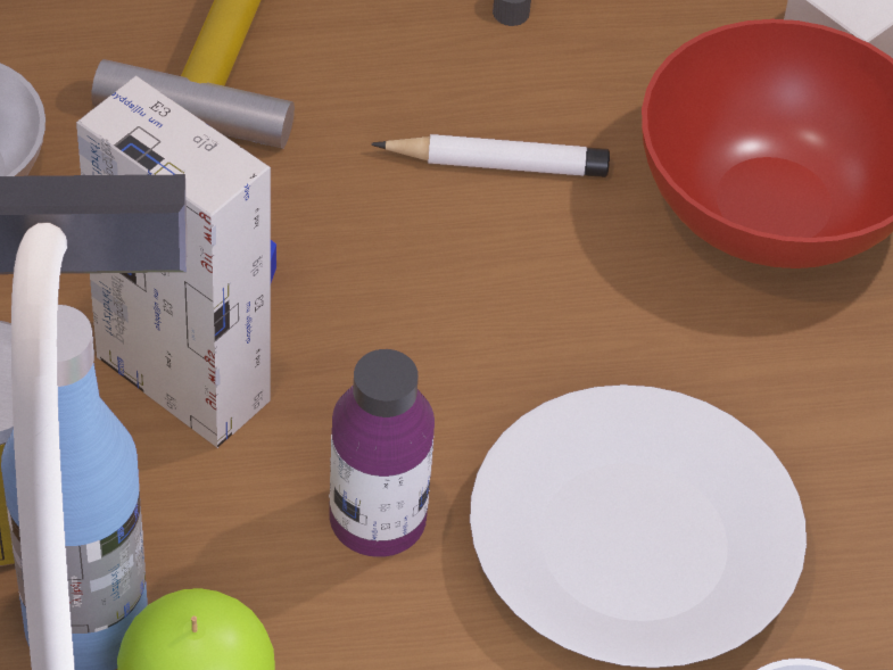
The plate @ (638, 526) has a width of 16 centimeters.
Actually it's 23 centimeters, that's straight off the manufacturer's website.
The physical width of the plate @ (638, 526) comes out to 23 centimeters.
